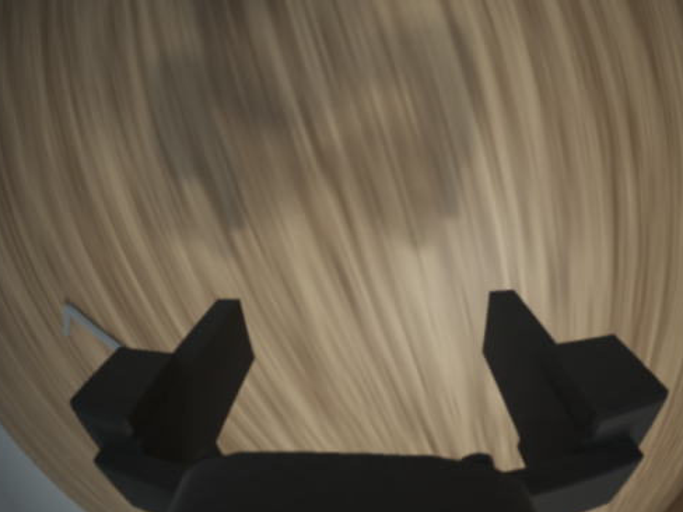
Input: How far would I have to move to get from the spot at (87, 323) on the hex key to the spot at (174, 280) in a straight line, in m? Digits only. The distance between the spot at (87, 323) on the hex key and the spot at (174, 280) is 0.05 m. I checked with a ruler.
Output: 0.05
